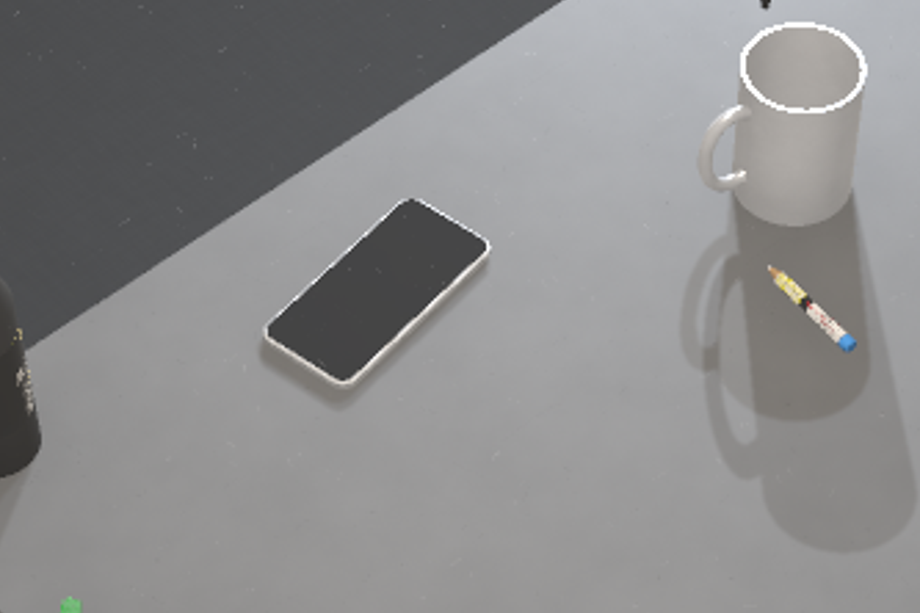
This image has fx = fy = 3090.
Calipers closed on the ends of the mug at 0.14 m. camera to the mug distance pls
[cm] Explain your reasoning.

Real size = 14.0 cm (given)
Edges: (753, 214), (838, 34)
Apparent size = sqrt((838 - 753)**2 + (214 - 34)**2) = 199 px
Distance = focal length * real size / apparent size = 3090 * 14.0 / 199 = 217.4 cm
